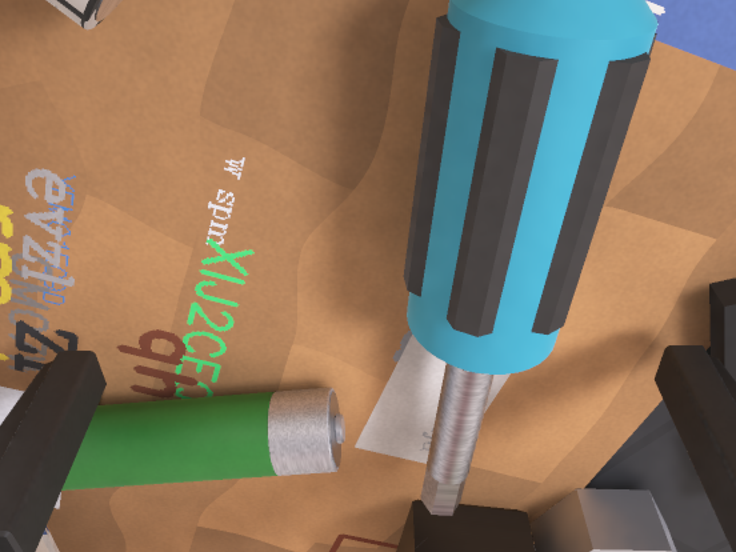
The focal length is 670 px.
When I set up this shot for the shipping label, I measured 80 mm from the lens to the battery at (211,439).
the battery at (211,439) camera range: 80 mm
